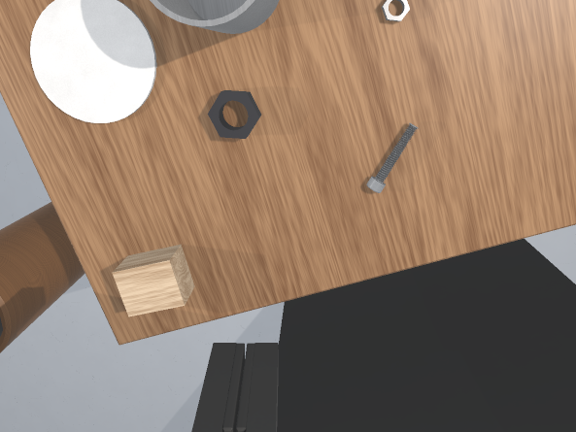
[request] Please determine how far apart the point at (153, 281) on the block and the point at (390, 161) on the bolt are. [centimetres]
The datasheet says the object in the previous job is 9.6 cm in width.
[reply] 19.9 cm
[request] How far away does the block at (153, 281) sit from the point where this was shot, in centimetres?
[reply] 38.8 cm
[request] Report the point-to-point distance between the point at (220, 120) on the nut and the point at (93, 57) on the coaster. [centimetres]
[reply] 10.2 cm
